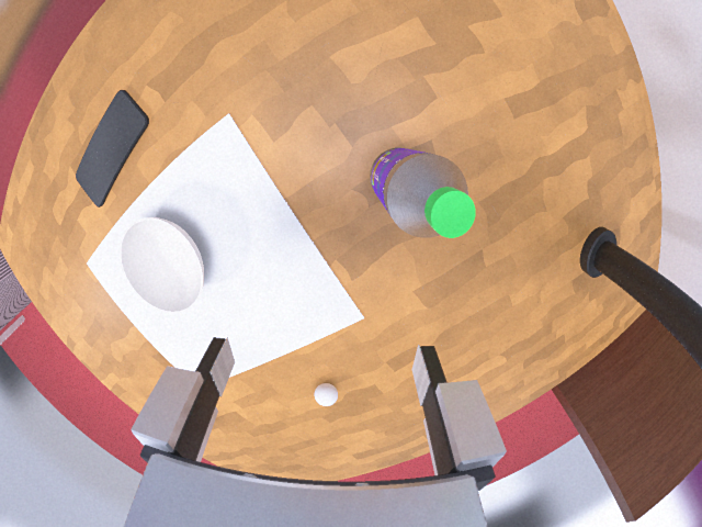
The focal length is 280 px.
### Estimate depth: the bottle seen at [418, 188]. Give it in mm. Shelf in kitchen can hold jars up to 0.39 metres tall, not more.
178 mm

